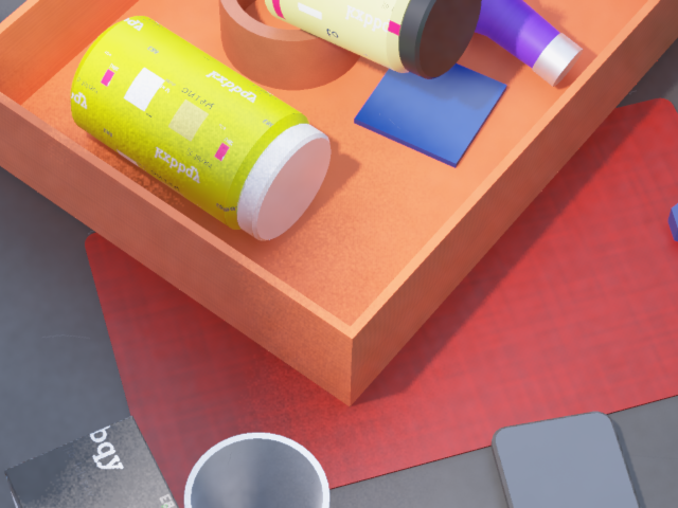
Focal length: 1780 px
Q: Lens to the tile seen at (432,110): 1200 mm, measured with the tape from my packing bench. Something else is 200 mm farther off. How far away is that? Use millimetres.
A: 1400 mm
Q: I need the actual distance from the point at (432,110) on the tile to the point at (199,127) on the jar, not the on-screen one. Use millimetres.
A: ~183 mm
